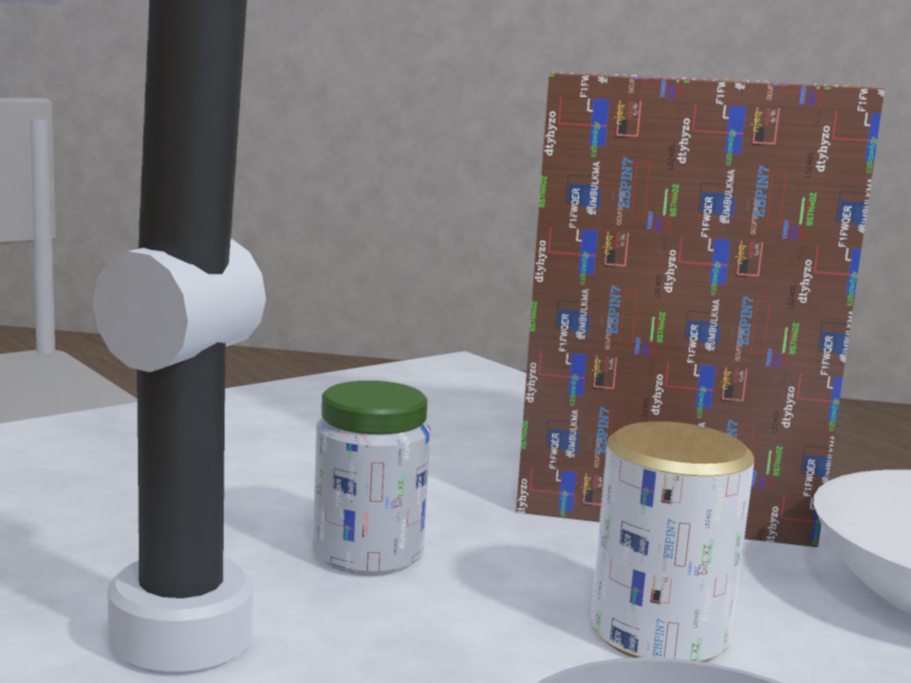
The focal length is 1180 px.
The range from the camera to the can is 59 cm.
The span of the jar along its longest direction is 11 cm.
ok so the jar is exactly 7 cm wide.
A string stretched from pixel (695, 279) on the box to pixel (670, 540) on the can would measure 22 cm.
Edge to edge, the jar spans 7 cm.
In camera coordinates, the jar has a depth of 72 cm.
